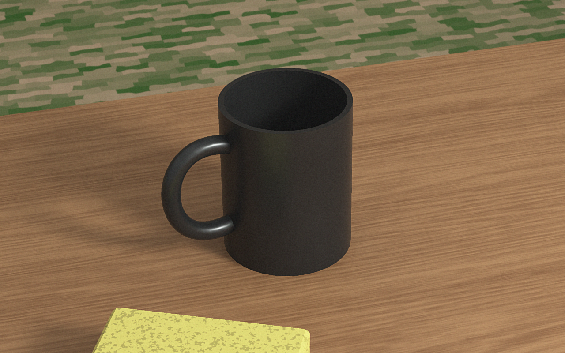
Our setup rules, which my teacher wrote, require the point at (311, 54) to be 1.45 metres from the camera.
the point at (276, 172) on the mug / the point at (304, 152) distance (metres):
0.02
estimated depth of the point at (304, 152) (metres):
0.67
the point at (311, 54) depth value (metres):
2.64
